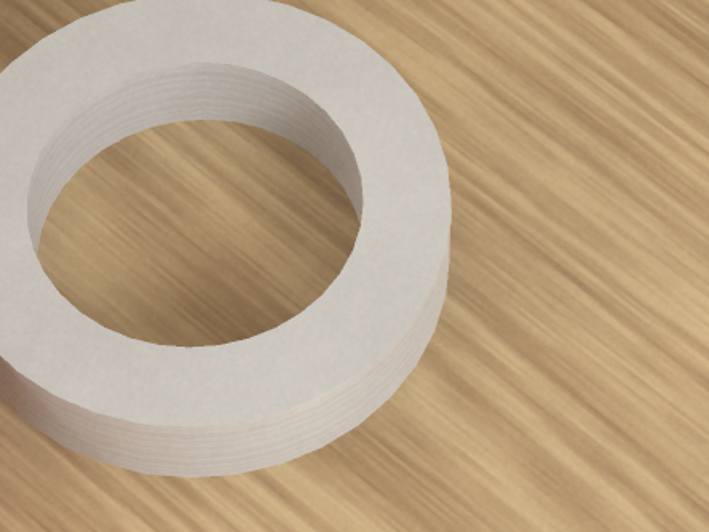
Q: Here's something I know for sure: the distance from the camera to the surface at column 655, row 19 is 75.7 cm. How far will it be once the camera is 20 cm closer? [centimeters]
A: 55.7 cm
